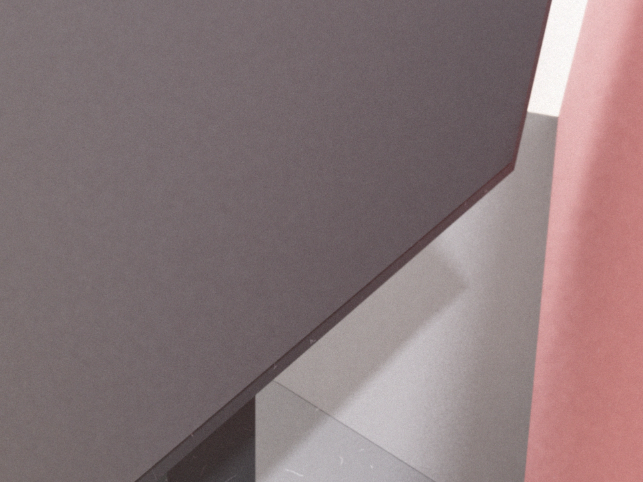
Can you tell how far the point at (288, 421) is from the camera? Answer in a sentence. The point at (288, 421) sits about 0.477 meters away.
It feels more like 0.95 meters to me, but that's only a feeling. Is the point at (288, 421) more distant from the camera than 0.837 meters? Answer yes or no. no
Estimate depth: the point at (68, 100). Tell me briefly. About 0.199 meters from the camera.
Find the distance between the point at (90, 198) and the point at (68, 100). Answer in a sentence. I'd say 0.031 meters.
